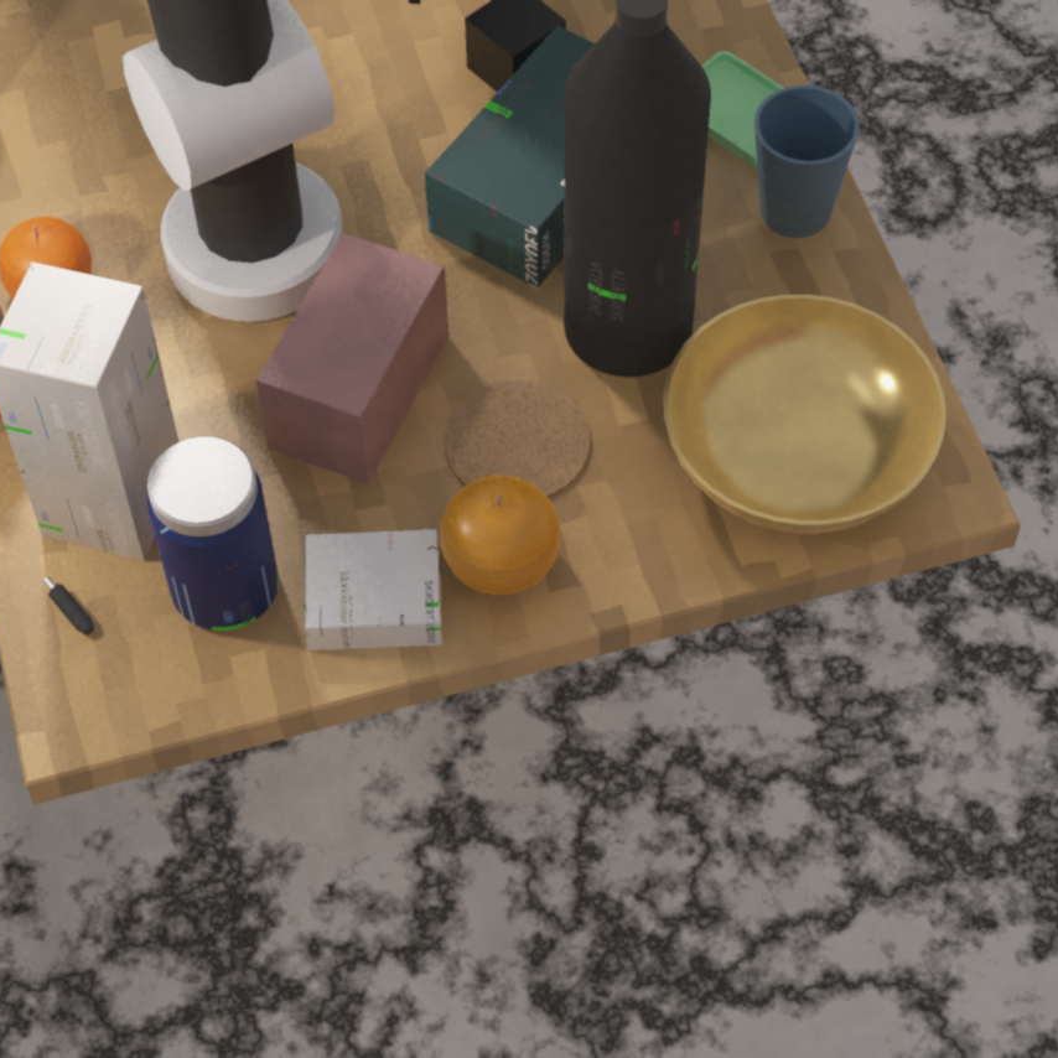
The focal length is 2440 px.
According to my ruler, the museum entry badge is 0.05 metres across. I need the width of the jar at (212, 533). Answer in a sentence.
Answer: Measured across, the jar at (212, 533) comes to 0.07 metres.
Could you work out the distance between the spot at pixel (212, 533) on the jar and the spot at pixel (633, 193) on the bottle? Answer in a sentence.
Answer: The spot at pixel (212, 533) on the jar and the spot at pixel (633, 193) on the bottle are 0.33 metres apart.
